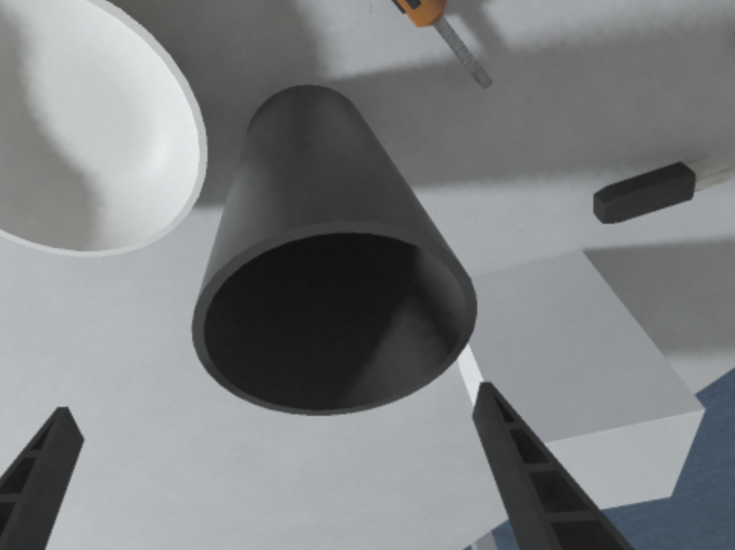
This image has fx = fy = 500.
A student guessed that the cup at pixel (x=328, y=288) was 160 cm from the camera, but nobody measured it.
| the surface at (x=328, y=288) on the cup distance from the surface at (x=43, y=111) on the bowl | 13 cm |
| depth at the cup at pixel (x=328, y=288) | 18 cm |
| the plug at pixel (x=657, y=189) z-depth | 24 cm |
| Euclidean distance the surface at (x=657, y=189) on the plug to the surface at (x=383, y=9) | 15 cm |
